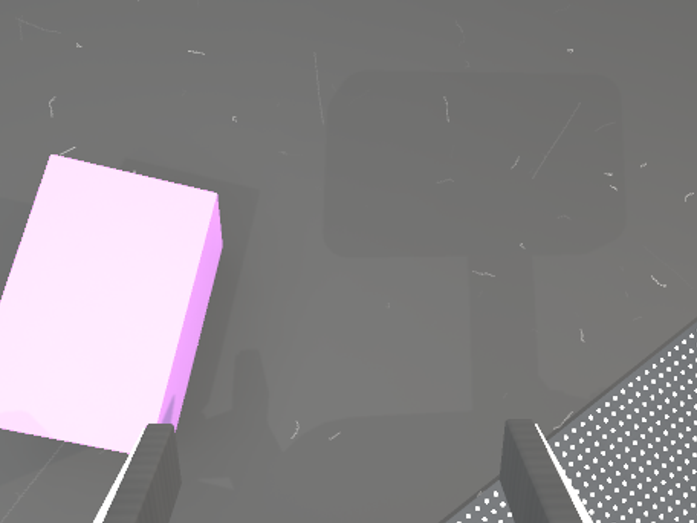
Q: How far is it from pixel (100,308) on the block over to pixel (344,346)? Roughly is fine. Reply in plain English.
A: Somewhere around 0.09 meters.
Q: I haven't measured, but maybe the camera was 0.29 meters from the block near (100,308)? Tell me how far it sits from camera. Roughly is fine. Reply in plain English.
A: I'd estimate 0.16 meters.
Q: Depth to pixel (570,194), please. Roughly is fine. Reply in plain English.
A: The camera is 0.25 meters from pixel (570,194).
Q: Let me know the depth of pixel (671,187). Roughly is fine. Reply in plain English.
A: Its depth is about 0.26 meters.
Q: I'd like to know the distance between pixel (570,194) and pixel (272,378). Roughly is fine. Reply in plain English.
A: Somewhere around 0.14 meters.
